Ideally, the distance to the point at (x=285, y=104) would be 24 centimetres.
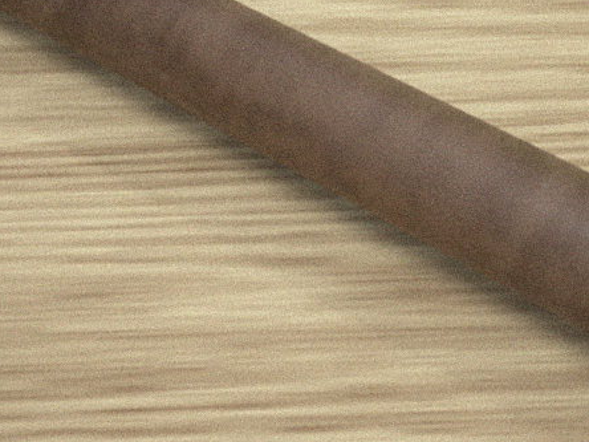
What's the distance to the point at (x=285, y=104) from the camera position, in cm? 19.7 centimetres
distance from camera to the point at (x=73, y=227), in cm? 21.1 centimetres
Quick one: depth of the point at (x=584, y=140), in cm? 21.7 centimetres
